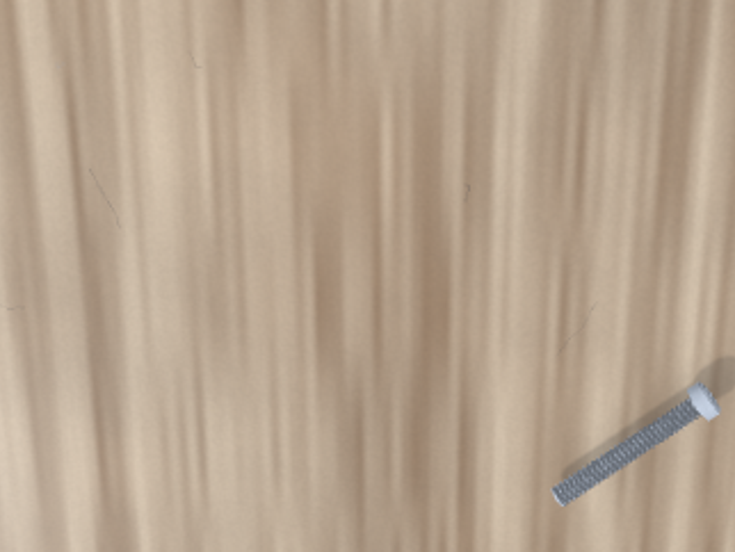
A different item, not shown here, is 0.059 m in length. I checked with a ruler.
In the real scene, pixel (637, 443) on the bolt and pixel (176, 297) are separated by 0.08 m, point to point.
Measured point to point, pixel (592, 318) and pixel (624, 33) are 0.05 m apart.
